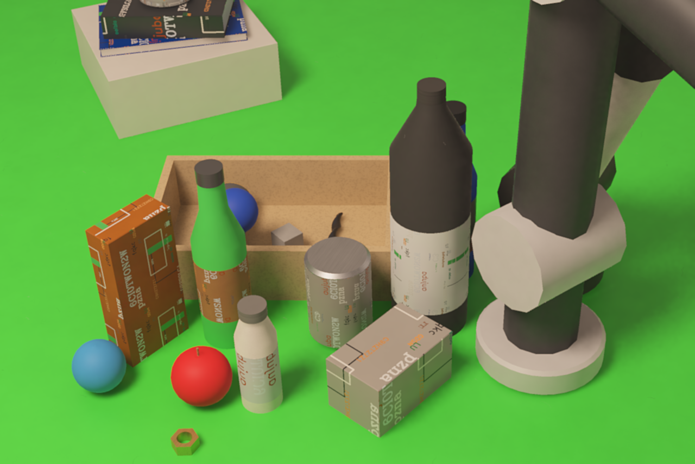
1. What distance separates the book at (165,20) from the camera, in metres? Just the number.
1.69
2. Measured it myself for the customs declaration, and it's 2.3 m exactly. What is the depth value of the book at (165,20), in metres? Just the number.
2.3
